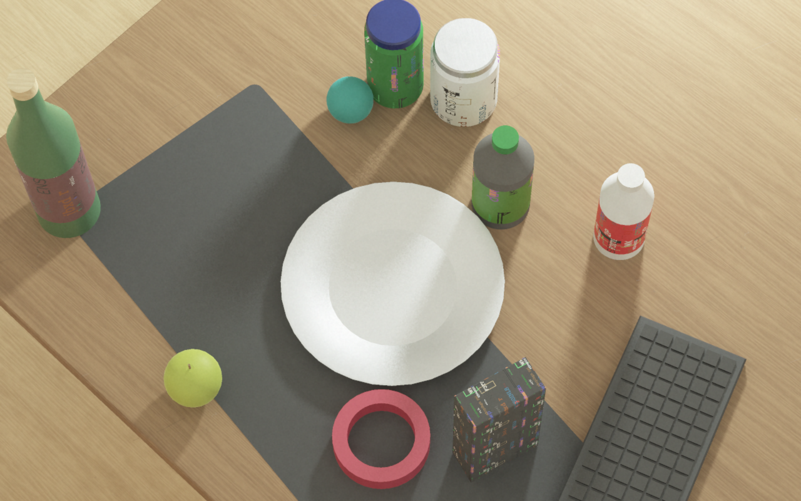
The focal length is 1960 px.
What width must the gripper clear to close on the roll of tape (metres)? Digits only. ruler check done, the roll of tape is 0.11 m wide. 0.11
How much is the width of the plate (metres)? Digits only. 0.26
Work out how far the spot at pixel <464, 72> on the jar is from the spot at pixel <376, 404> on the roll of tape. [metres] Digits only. 0.4
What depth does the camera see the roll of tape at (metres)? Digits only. 2.25
